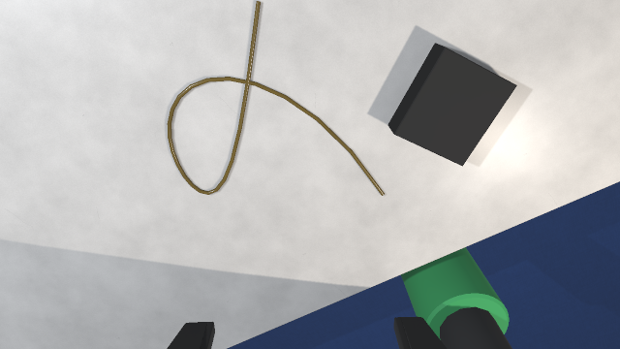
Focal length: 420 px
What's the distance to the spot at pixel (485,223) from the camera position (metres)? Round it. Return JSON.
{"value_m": 0.41}
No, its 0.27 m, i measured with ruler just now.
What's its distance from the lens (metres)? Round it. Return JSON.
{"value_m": 0.27}
